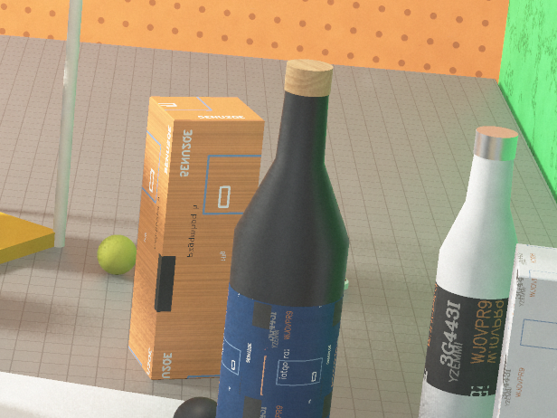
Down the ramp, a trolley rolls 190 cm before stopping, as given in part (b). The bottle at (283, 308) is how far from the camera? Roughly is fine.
146 cm
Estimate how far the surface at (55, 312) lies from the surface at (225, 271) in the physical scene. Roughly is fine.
19 cm
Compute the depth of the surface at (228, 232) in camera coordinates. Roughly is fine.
170 cm
